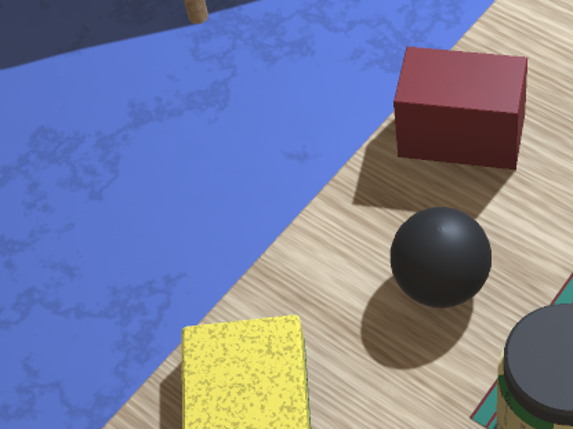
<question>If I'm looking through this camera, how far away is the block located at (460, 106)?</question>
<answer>791 millimetres.</answer>
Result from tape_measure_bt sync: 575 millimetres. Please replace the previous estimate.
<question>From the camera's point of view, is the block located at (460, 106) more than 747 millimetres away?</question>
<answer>No.</answer>
